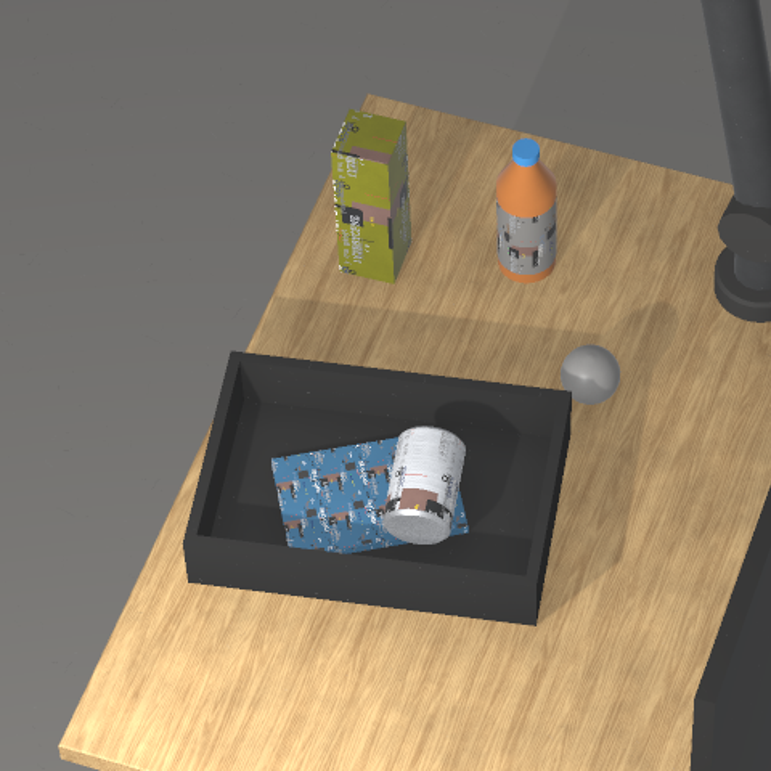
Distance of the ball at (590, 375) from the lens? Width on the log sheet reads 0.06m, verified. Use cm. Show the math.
Real size = 6.0 cm (as stated)
Edges: (561, 375), (619, 375)
Size in pixels = 619 - 561 = 58 px
Focal length ≈ 3730 px
Distance = focal length · real size / size in pixels = 3730 · 6.0 / 58 = 385.9 cm
